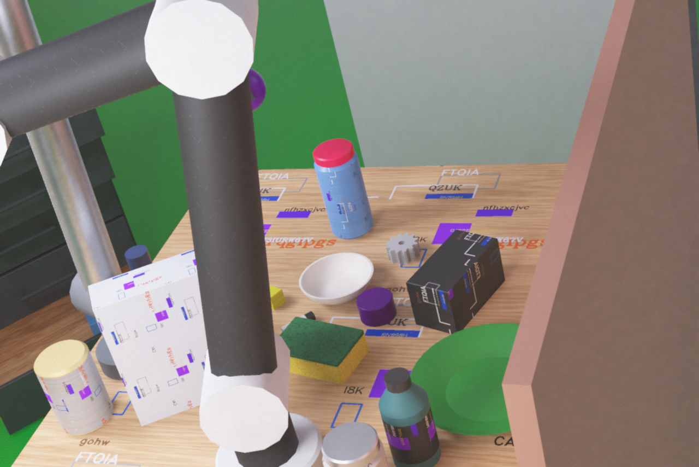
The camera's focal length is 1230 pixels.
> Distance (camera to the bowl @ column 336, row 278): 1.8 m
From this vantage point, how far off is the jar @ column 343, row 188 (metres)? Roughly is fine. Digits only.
1.8
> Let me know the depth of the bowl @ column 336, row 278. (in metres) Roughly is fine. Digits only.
1.8
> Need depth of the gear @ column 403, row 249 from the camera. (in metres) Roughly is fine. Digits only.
1.8
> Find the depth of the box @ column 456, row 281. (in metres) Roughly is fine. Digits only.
1.6
